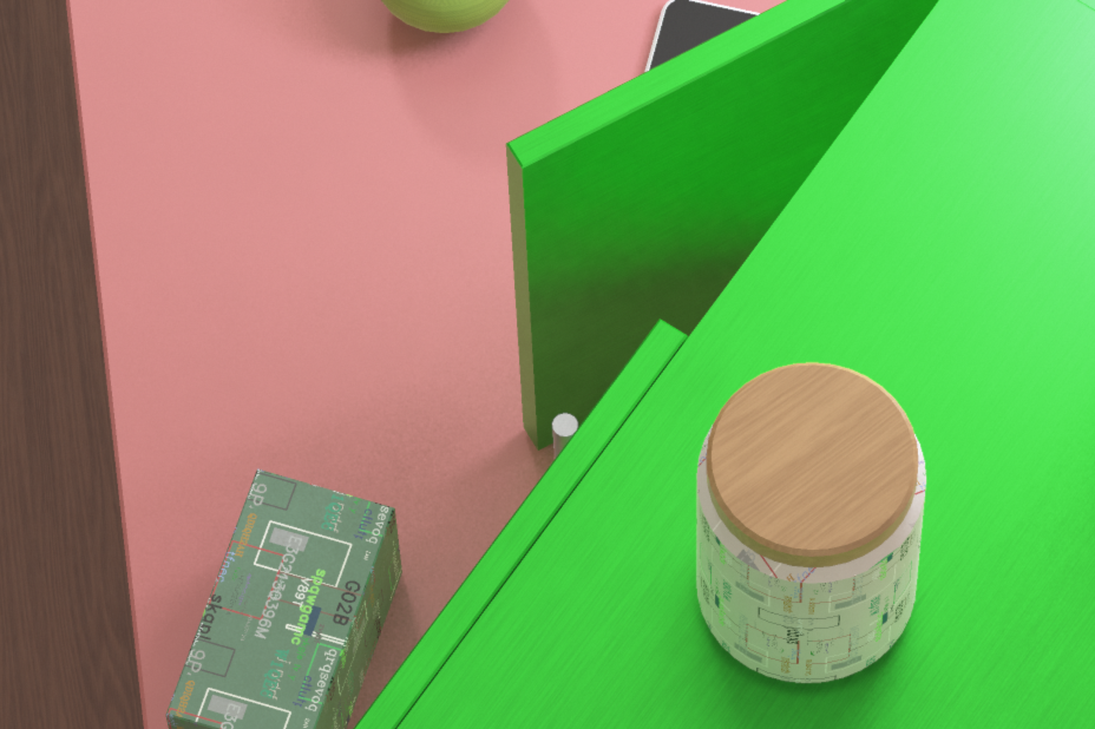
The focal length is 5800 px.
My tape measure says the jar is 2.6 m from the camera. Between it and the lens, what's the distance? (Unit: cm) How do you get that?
Depth: about 260.0 cm, as given
So the depth is 260.0 cm.
